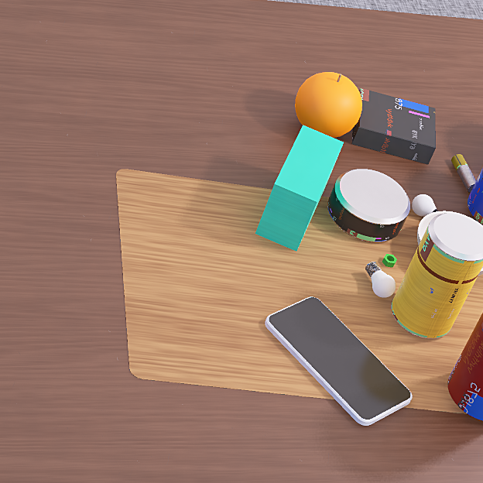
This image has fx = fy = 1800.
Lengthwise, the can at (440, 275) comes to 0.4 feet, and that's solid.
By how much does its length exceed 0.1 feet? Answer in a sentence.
Going by the figure you gave, it's 0.3 feet.

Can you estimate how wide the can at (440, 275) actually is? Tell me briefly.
0.2 feet wide.

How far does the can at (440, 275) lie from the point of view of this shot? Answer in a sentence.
The camera is 5.3 feet from the can at (440, 275).

